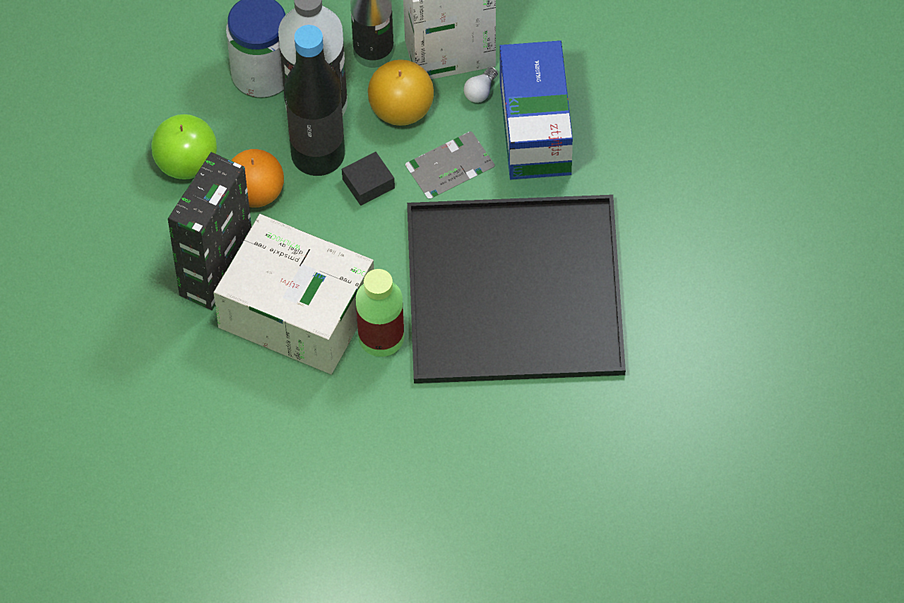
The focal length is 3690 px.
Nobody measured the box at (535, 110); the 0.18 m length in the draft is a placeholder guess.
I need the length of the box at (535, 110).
Approx. 0.15 m
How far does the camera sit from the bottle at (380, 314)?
Approx. 3.9 m
